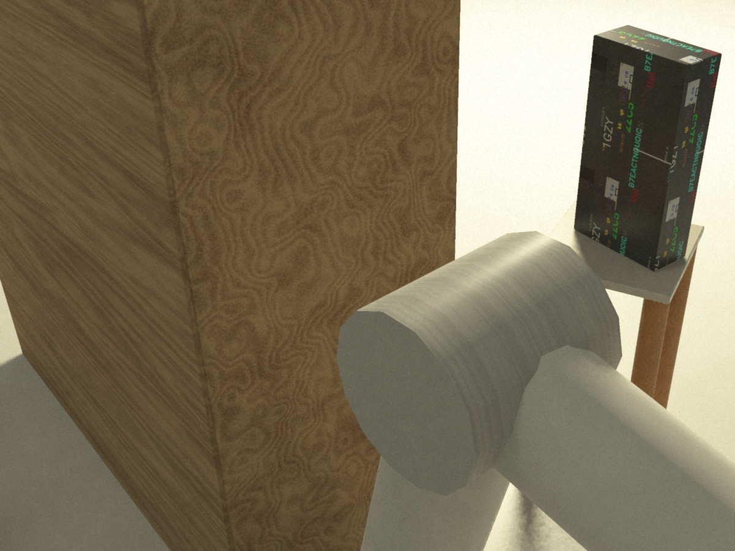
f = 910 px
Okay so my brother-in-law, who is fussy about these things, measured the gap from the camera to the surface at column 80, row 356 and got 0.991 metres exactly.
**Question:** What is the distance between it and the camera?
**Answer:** 0.991 metres

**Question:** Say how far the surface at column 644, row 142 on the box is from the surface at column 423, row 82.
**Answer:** approximately 0.254 metres

